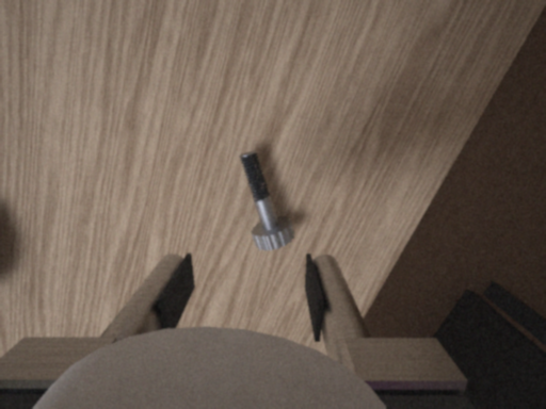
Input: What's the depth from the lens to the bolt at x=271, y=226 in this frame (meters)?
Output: 0.227 meters
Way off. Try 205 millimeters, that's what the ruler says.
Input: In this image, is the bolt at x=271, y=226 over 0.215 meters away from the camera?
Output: no
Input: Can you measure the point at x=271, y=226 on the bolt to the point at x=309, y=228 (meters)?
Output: 0.045 meters
